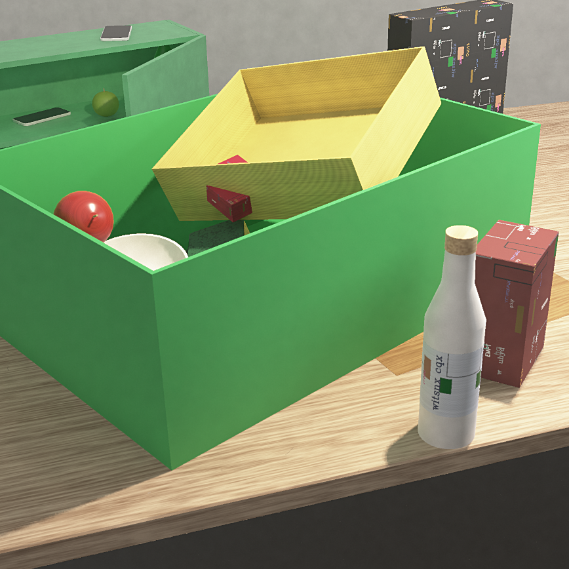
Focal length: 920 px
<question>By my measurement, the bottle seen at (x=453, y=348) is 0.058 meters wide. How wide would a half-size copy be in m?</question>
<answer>0.029 meters</answer>
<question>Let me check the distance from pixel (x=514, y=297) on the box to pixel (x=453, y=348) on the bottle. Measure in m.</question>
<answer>0.142 meters</answer>
